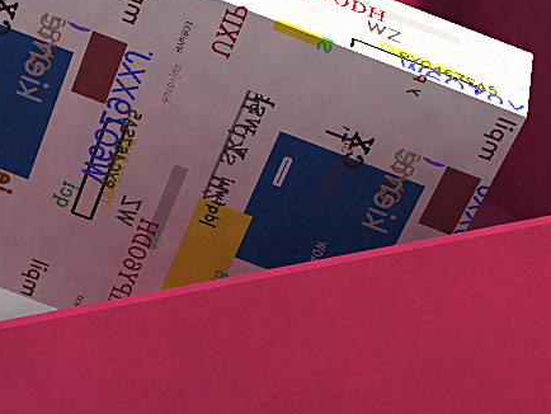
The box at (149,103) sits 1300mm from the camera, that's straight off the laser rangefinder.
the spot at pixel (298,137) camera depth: 1299mm
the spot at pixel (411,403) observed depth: 1188mm
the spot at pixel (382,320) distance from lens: 1158mm
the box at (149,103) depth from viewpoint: 1300mm
